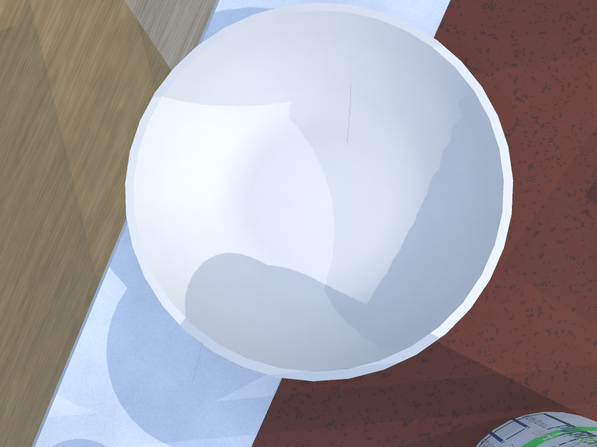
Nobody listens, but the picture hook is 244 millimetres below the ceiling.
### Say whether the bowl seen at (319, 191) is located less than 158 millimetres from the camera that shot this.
no

